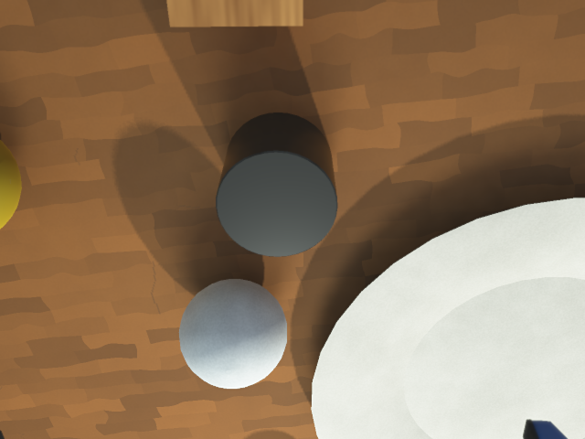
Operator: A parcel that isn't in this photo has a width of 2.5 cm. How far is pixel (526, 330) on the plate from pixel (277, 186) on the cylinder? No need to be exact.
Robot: 14 cm
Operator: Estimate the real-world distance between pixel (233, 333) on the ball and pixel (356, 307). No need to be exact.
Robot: 5 cm
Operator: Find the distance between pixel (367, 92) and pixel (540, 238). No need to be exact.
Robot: 9 cm
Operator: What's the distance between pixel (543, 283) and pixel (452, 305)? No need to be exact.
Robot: 4 cm
